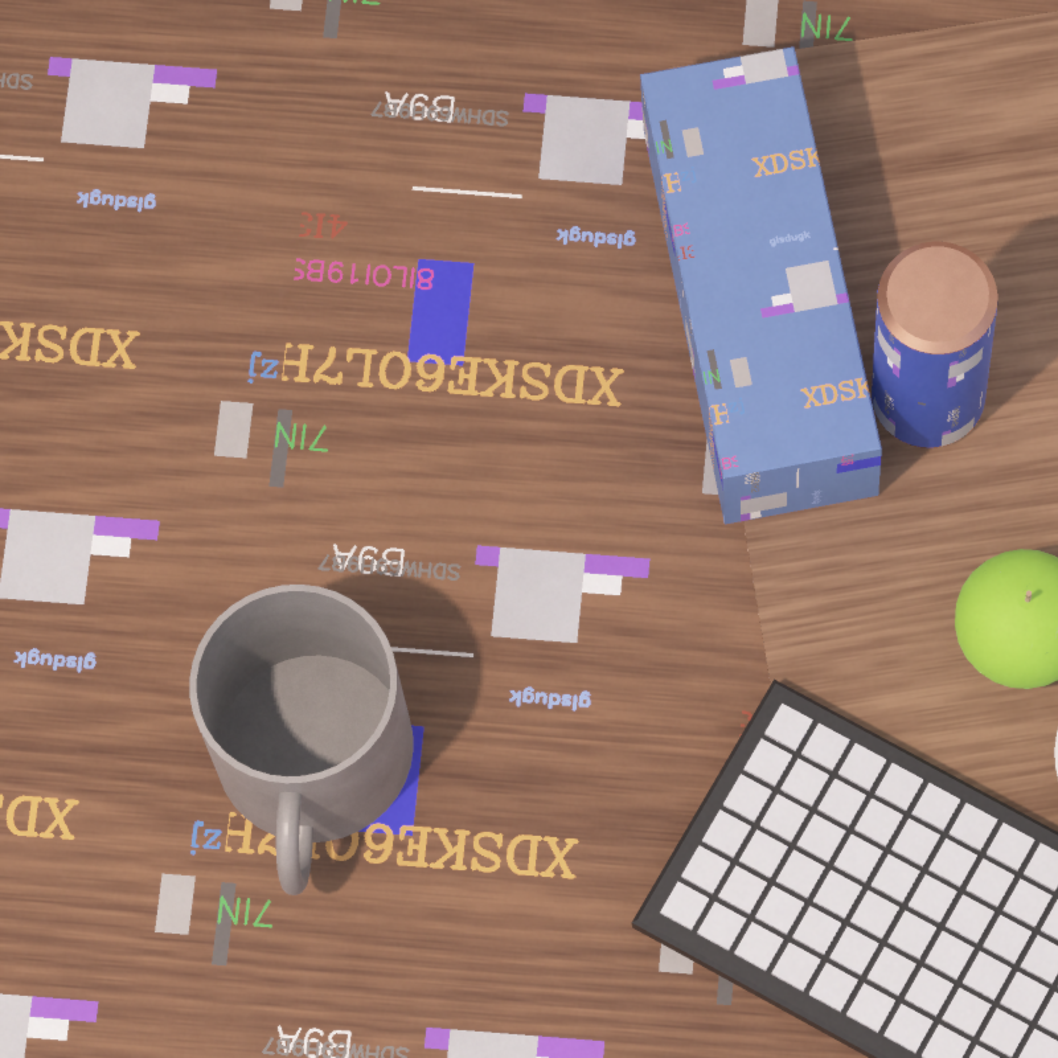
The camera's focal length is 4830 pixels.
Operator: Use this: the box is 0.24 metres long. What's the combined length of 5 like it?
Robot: That would be 1.2 metres.
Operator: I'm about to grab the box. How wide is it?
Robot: 0.09 metres
